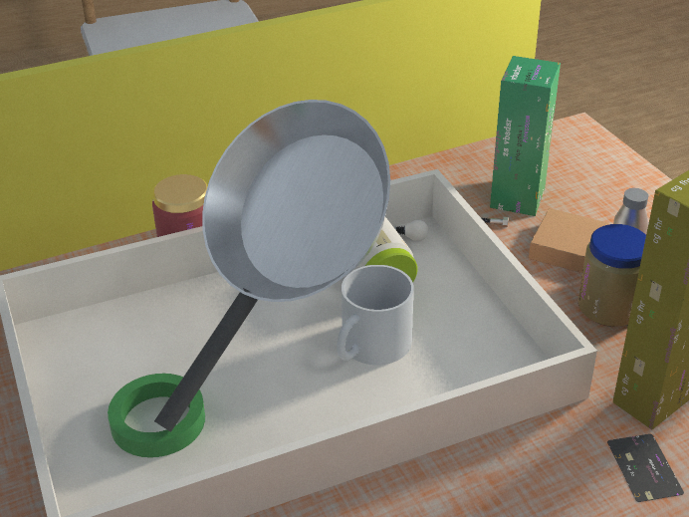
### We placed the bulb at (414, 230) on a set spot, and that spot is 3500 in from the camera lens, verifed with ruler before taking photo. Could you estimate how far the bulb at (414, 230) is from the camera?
About 55.8 in, going by the photo. Is 3500 in a typo?

